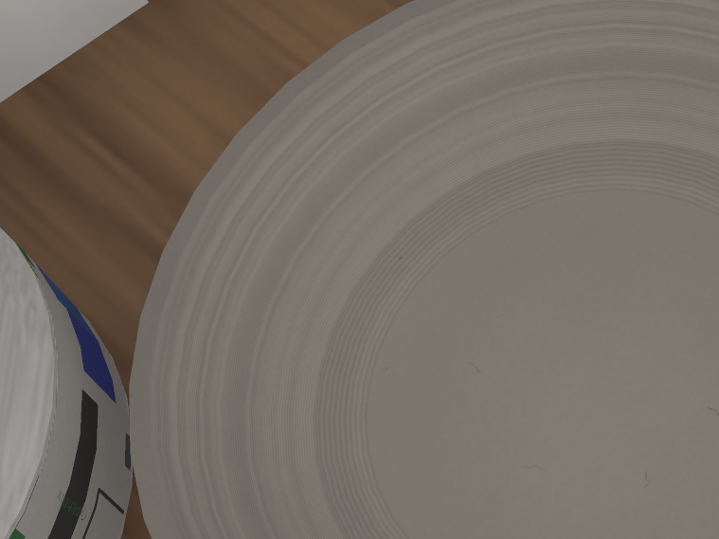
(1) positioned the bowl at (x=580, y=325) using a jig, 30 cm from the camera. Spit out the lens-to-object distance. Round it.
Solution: The depth of the bowl at (x=580, y=325) is 30 cm.
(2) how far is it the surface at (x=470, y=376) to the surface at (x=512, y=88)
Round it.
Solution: Between the surface at (x=470, y=376) and the surface at (x=512, y=88), the distance is 4 cm.
